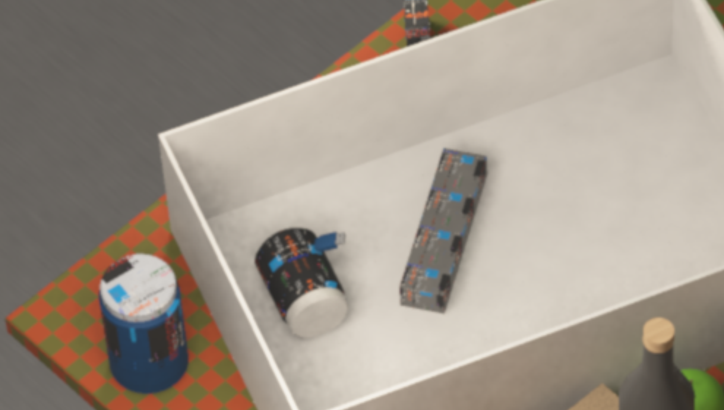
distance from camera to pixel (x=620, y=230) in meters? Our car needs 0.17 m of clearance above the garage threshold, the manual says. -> 4.43 m
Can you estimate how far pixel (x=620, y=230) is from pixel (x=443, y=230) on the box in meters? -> 0.19 m
